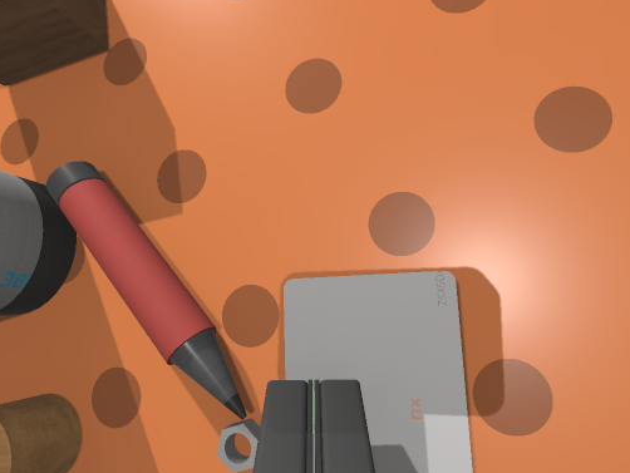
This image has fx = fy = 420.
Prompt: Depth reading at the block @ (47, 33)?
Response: 6.3 inches

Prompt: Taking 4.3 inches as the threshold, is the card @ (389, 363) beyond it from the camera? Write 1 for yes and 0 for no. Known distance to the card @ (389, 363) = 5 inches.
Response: 1

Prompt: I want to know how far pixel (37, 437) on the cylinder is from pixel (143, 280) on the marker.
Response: 2.4 inches

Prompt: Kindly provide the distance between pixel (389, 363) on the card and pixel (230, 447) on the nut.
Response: 2.2 inches

